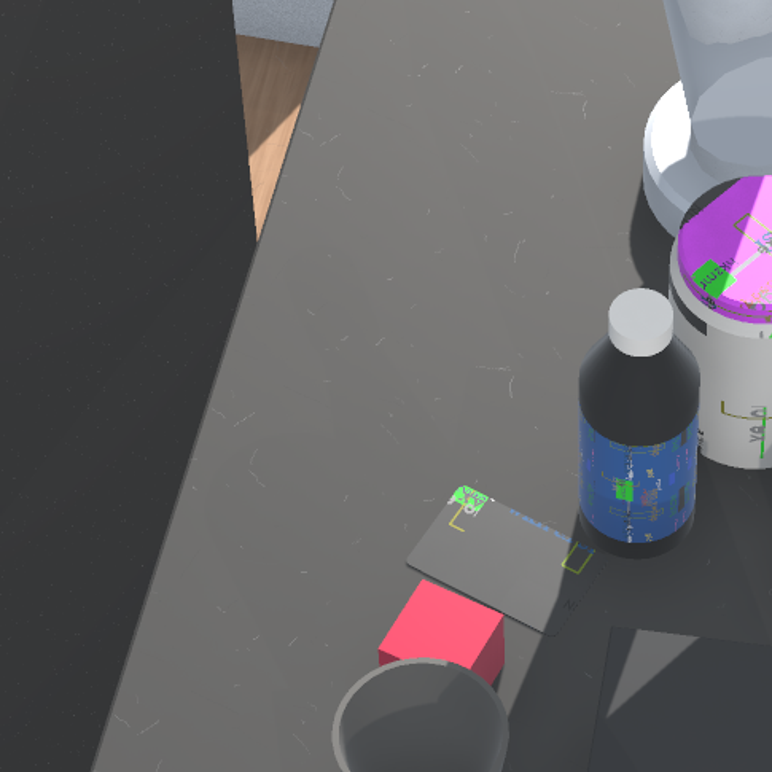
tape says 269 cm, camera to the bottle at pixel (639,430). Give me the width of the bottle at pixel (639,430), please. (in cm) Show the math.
Depth = 269.0 cm (from the question)
Opposite edges: (580, 422), (698, 424)
Span in the image = √((698 − 580)² + (424 − 422)²) = 118 px
Focal length ≈ 4150 px
True span = depth × span in the image / focal length = 269.0 × 118 / 4150 = 7.6 cm
